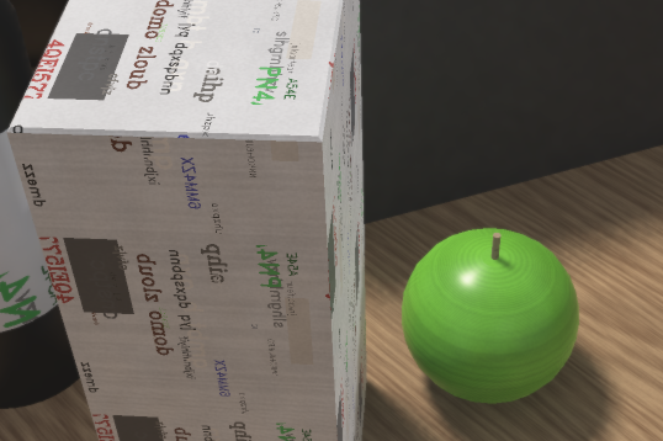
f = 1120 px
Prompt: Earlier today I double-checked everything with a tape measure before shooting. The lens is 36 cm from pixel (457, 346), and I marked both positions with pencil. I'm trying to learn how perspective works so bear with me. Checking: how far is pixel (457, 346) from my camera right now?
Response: 36 cm

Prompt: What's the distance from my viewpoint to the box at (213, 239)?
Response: 23 cm

